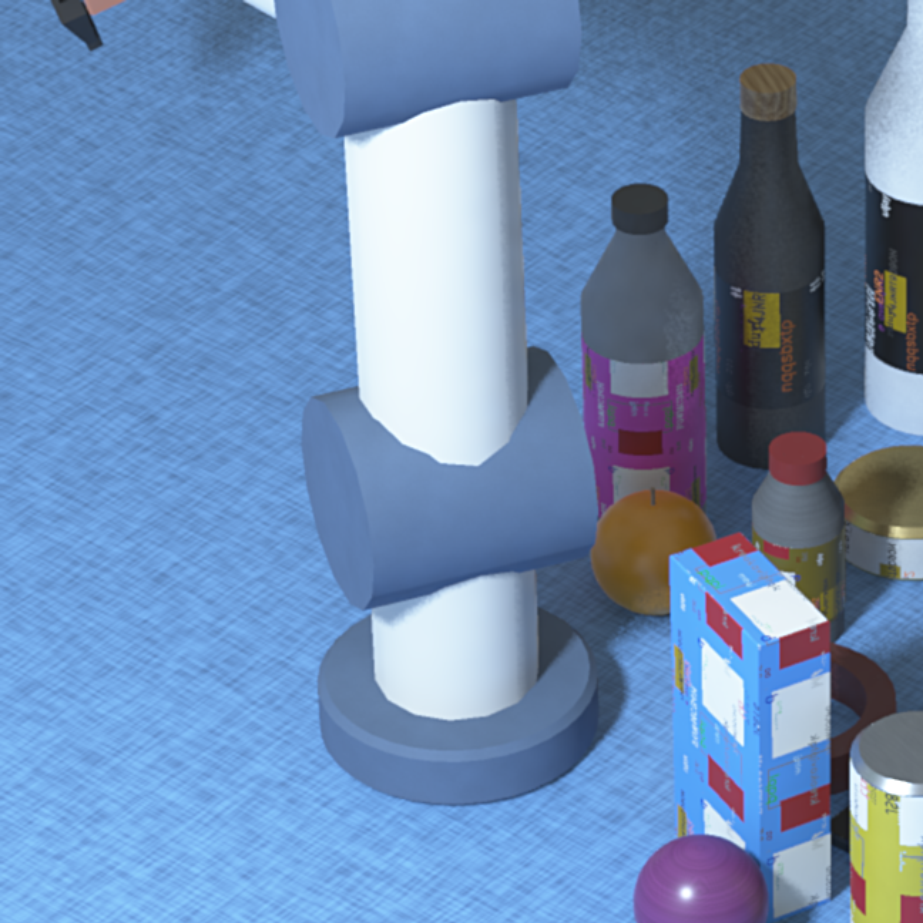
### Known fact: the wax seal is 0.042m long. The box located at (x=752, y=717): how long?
0.16m

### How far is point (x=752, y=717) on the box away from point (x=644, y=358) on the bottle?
0.32m

